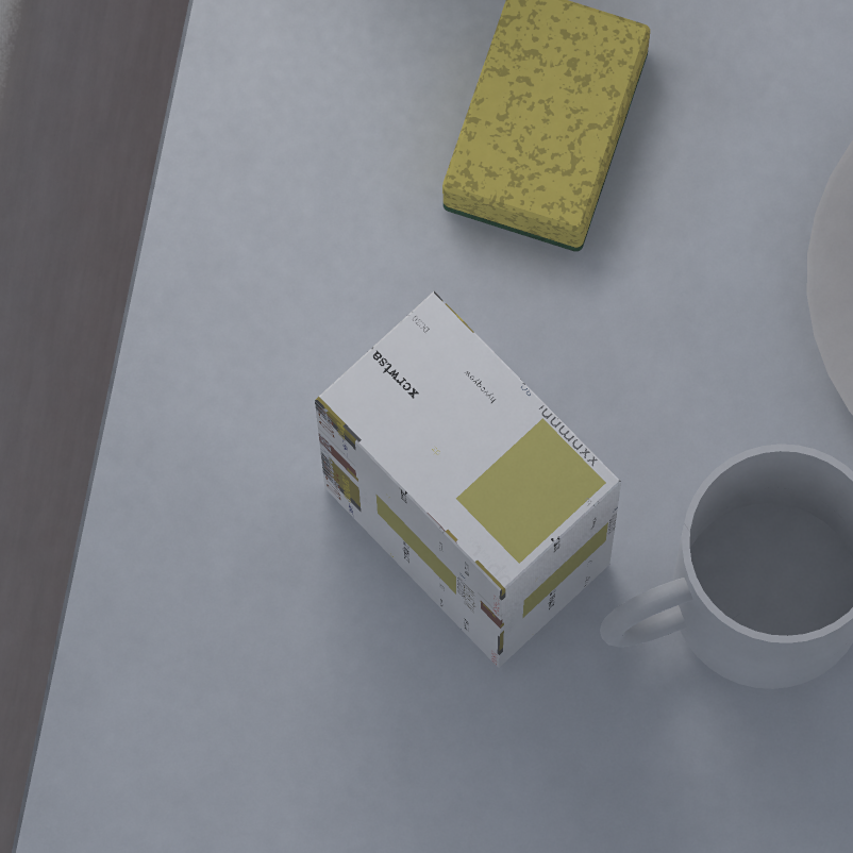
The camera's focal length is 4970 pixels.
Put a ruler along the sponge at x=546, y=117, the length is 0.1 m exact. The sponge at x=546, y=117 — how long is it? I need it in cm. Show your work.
True size ~ 10.0 cm (from the question)
No estimate is needed, so the answer is 10.0 cm.
